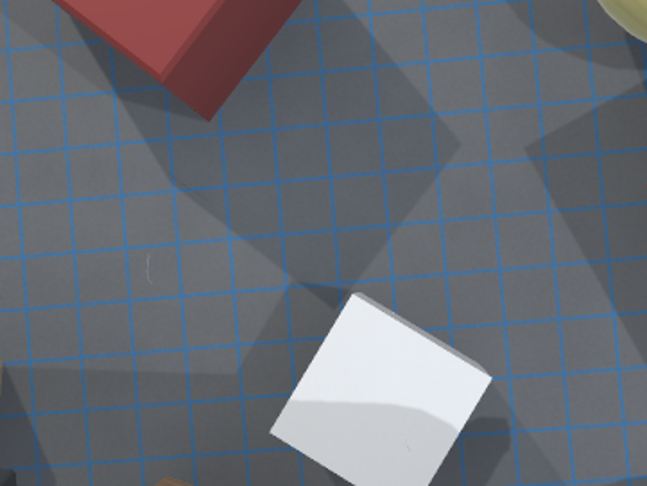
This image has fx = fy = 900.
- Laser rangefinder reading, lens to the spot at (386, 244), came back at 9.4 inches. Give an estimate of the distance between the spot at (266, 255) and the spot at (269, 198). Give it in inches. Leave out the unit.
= 0.6
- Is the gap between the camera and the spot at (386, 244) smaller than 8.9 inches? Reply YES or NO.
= NO
